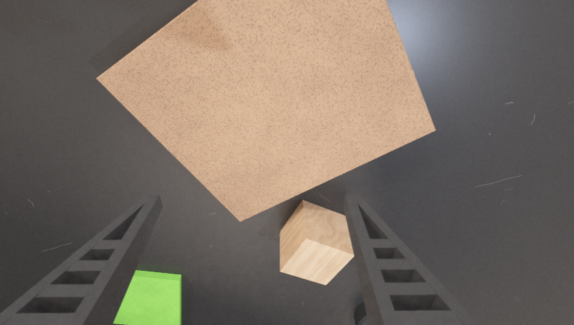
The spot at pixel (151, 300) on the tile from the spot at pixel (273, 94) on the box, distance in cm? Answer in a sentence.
The spot at pixel (151, 300) on the tile and the spot at pixel (273, 94) on the box are 29.6 centimetres apart.

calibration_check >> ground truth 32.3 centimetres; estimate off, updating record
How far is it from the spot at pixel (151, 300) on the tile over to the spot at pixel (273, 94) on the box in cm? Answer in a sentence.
The straight-line distance between the spot at pixel (151, 300) on the tile and the spot at pixel (273, 94) on the box is 32.3 centimetres.

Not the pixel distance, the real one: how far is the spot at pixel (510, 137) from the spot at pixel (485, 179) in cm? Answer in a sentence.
A string stretched from the spot at pixel (510, 137) to the spot at pixel (485, 179) would measure 4.6 centimetres.

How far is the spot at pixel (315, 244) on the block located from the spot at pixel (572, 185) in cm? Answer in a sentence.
The segment joining the spot at pixel (315, 244) on the block and the spot at pixel (572, 185) has a length of 25.9 centimetres.

